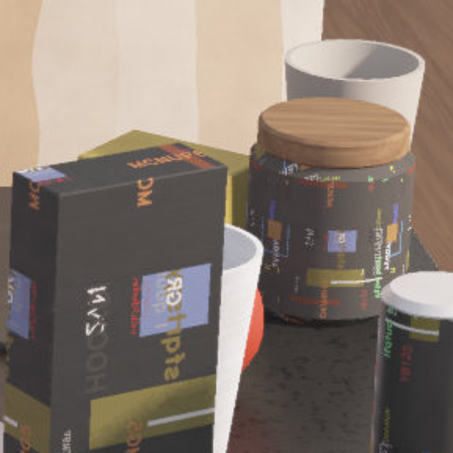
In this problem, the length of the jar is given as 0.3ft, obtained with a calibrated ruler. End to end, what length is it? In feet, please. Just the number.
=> 0.3
